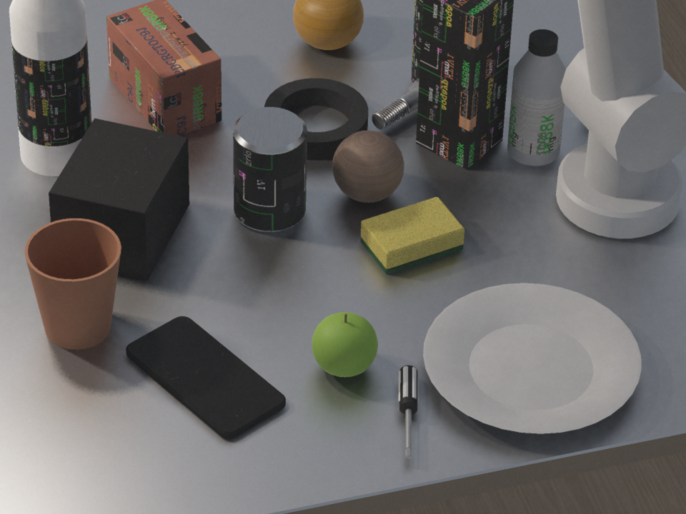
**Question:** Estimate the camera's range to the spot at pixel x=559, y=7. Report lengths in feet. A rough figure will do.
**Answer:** 10 feet from the camera.

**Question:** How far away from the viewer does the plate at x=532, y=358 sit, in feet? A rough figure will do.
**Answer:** The camera is 8 feet from the plate at x=532, y=358.

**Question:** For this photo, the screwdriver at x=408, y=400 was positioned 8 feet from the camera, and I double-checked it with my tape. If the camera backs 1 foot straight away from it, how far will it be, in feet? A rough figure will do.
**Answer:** Going by the figure you gave, it's 9 feet.

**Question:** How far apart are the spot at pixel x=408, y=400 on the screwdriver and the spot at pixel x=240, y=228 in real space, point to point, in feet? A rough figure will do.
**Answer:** I get 1 foot.

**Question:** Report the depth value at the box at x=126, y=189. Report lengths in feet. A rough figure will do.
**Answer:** 8 feet.

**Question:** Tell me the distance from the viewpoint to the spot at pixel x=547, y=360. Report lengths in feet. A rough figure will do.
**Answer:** 8 feet from the camera.

